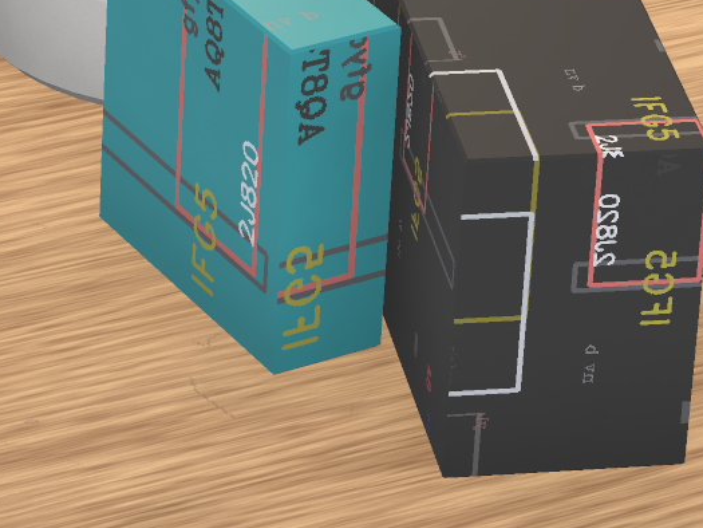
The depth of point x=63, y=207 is 4.6ft.
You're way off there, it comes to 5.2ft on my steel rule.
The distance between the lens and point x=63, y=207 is 5.2ft.
